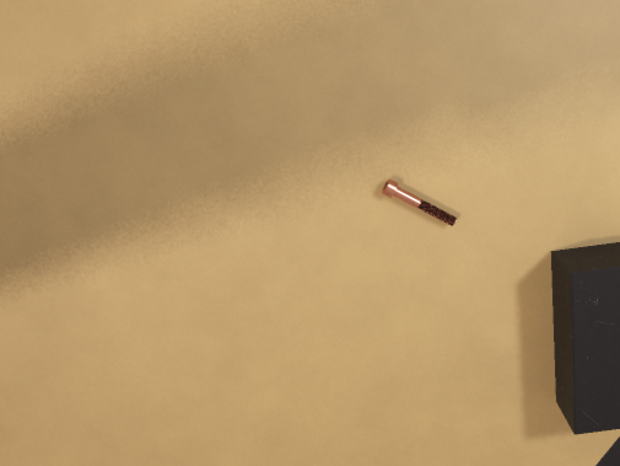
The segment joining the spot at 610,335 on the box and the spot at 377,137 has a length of 16.7 cm.
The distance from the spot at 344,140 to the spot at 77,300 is 18.2 cm.
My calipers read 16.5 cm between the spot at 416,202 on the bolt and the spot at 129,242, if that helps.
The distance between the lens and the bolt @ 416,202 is 32.7 cm.
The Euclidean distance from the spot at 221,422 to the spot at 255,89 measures 21 cm.
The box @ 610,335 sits 31.5 cm from the camera.
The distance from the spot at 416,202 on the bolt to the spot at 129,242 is 16.5 cm.
